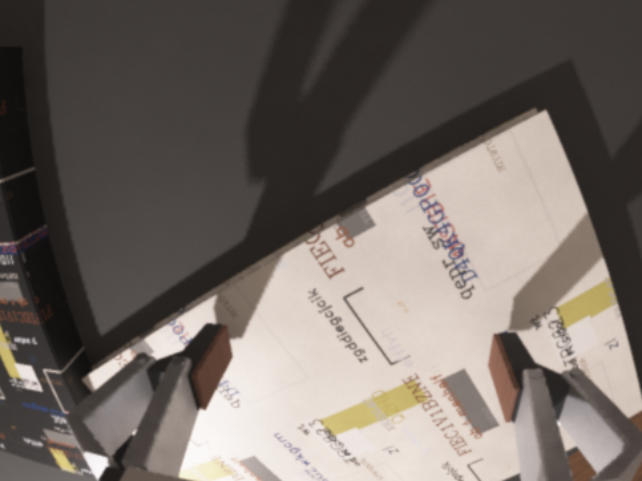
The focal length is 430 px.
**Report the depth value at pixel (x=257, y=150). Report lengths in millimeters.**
approx. 154 mm

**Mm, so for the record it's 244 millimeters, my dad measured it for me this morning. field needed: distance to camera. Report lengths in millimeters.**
244 mm

